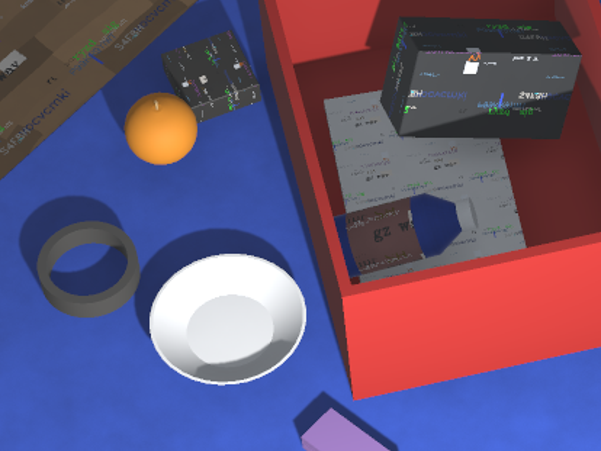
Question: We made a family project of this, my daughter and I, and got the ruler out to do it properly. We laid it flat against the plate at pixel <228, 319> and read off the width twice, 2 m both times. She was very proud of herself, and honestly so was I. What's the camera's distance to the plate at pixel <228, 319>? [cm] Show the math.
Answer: 2 m can't be right, so I'll go by the picture.
Real span ≈ 14.3 cm
Edges: (150, 319), (305, 319)
Span in pixels = 305 − 150 = 155 px
Focal length ≈ 2950 px
Distance = focal length × real span / span in pixels = 2950 × 14.3 / 155 = 272.2 cm
